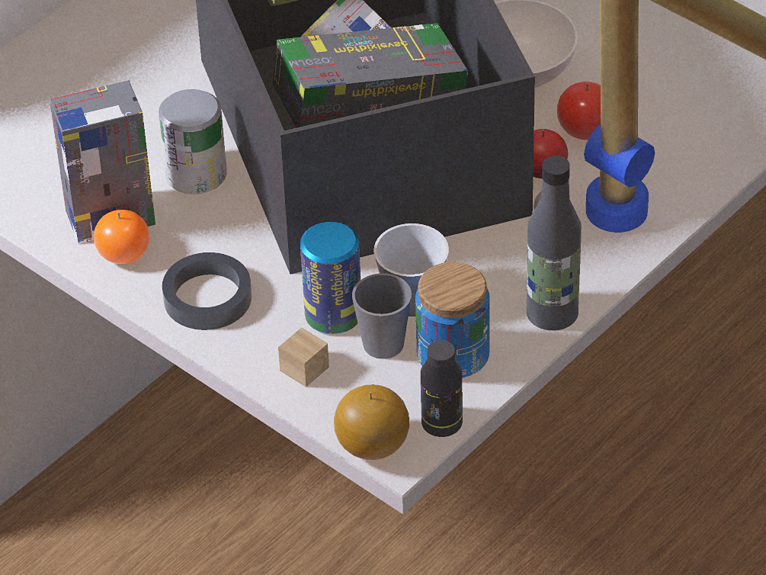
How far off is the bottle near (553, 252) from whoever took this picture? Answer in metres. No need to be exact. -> 3.1 m
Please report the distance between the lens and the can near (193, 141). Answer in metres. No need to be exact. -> 3.3 m
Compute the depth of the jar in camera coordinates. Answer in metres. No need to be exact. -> 3 m
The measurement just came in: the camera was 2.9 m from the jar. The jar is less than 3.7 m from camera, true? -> Yes
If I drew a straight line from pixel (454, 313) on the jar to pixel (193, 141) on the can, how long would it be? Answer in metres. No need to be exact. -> 0.4 m
